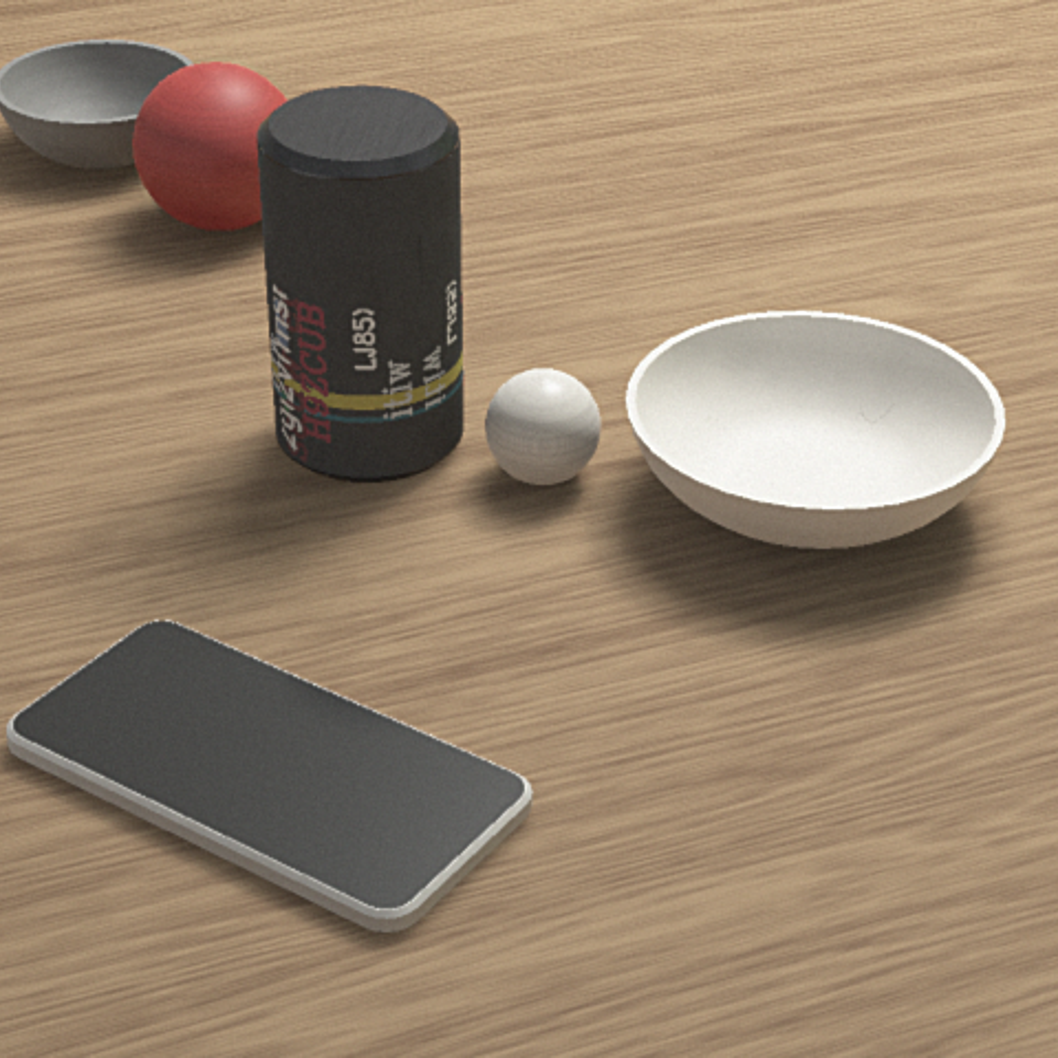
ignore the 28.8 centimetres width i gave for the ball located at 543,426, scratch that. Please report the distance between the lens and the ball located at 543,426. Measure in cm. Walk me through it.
Actual size: about 3.9 cm
Opposite edges: (501, 386), (583, 467)
Size in the image = sqrt((583 - 501)^2 + (467 - 386)^2) = 115 px
Focal length: about 2470 px
Distance from the camera = focal length * actual size / size in the image = 2470 * 3.9 / 115 = 83.8 cm
